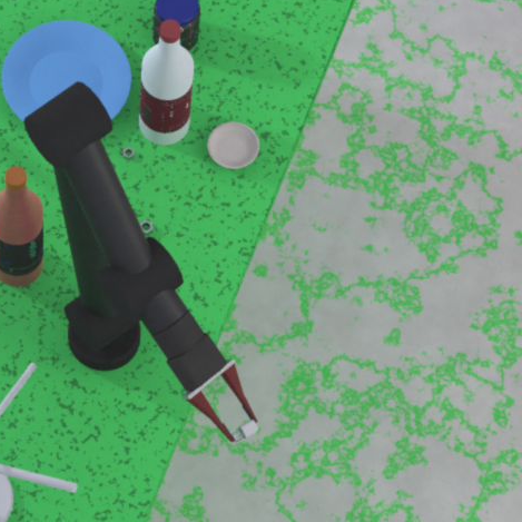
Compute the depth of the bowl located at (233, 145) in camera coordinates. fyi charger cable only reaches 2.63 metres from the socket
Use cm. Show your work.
True size ≈ 7.5 cm
Opposite edges: (208, 145), (258, 145)
Apparent size = 258 − 208 = 50 px
Focal length ≈ 3450 px
Depth = focal length × true size / apparent size = 3450 × 7.5 / 50 = 517.5 cm
